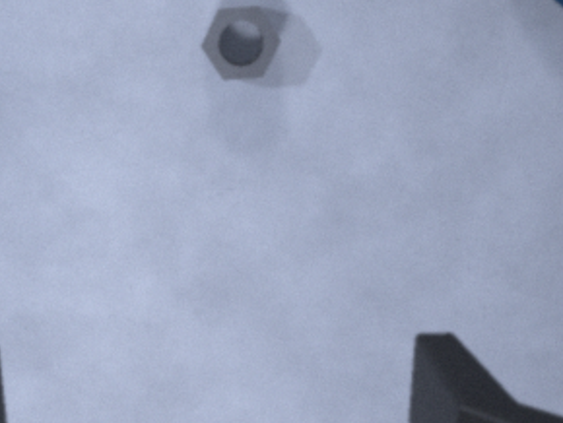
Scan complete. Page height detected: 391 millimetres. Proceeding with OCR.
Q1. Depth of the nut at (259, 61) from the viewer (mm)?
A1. 350

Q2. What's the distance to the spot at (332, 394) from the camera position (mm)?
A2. 446

